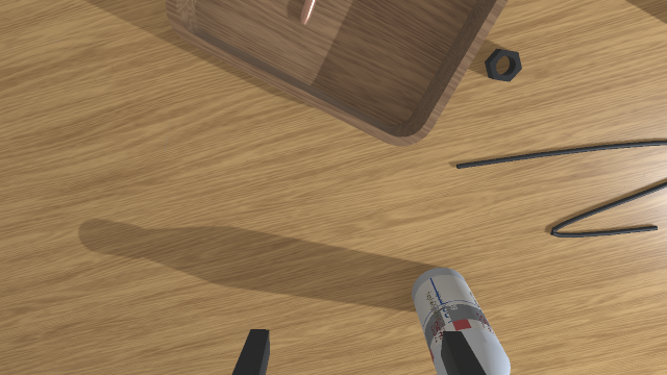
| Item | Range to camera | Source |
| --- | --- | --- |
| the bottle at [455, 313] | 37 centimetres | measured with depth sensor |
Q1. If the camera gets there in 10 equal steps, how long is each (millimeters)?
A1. 37 millimetres

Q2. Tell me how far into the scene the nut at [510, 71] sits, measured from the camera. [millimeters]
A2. about 369 millimetres

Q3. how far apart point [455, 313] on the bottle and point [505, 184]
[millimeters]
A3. about 129 millimetres

